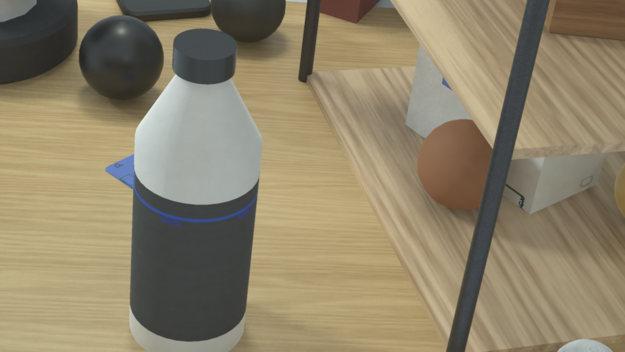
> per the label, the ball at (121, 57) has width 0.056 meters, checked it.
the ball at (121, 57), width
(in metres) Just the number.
0.056
